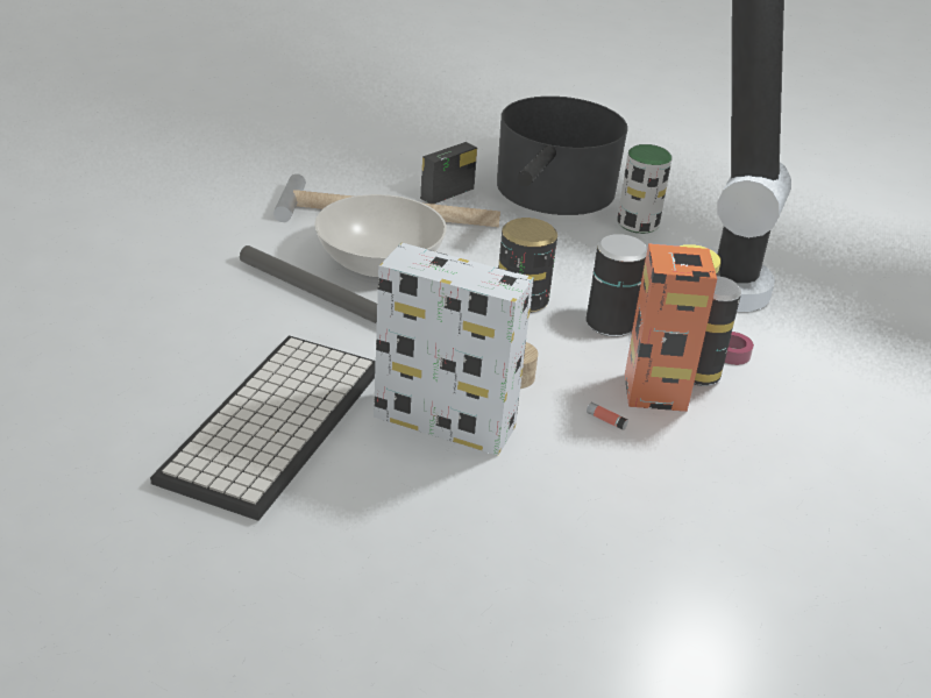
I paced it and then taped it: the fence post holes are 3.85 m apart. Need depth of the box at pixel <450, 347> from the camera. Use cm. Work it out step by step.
Physical size ≈ 16.5 cm
Opposite edges: (376, 340), (523, 358)
Apparent size = √((523 - 376)² + (358 - 340)²) = 148 px
Focal length ≈ 1160 px
Distance = focal length × physical size / apparent size = 1160 × 16.5 / 148 = 129.3 cm
